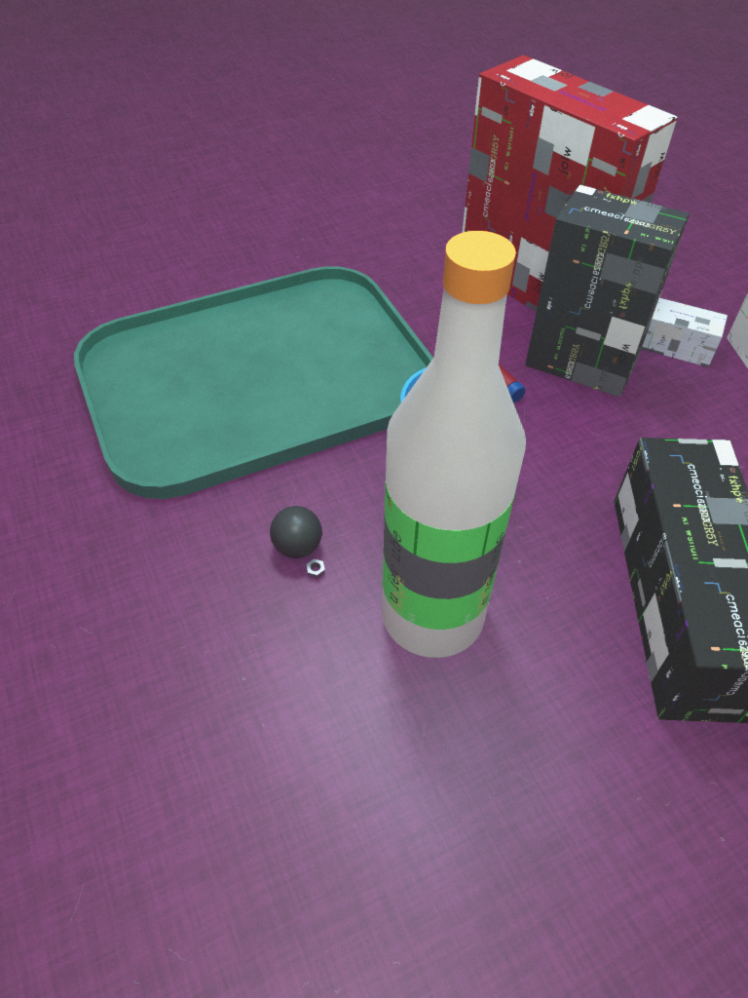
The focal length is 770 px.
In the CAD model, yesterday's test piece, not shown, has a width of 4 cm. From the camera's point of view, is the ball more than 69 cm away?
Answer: no
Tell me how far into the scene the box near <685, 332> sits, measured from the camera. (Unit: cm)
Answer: 72 cm
